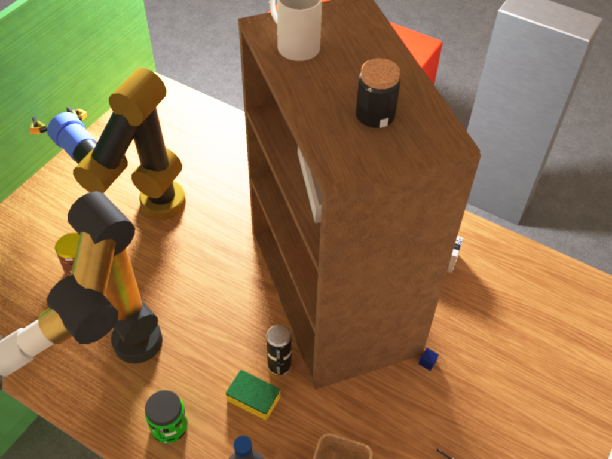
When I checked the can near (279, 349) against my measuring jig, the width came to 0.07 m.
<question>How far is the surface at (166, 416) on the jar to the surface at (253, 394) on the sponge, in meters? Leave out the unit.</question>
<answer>0.26</answer>
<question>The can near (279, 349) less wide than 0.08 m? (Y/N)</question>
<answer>Y</answer>
